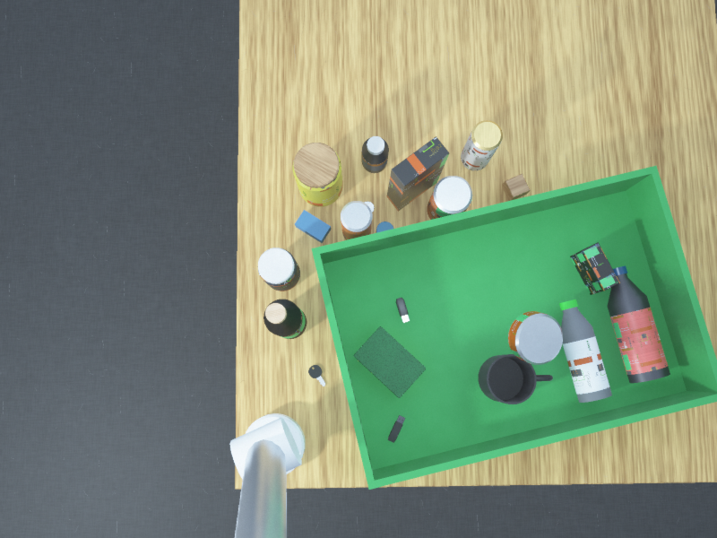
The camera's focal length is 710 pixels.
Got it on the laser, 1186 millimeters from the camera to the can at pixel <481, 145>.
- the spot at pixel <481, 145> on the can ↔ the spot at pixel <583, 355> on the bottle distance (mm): 399
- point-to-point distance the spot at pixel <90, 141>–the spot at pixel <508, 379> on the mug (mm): 1570
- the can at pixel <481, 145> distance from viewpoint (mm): 1186
